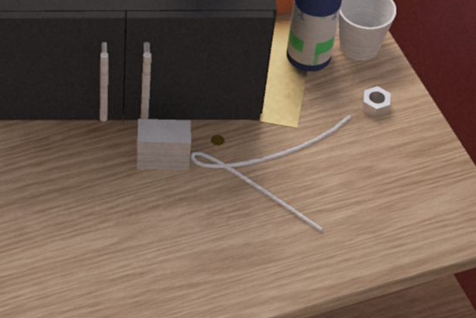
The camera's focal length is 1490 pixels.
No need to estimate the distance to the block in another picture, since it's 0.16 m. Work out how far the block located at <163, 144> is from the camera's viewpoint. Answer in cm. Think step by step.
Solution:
Actual span ≈ 7.6 cm
Edges: (137, 144), (190, 145)
Apparent span = √((190 − 137)² + (145 − 144)²) = 53 px
Distance = focal length × actual span / apparent span = 1490 × 7.6 / 53 = 213.7 cm
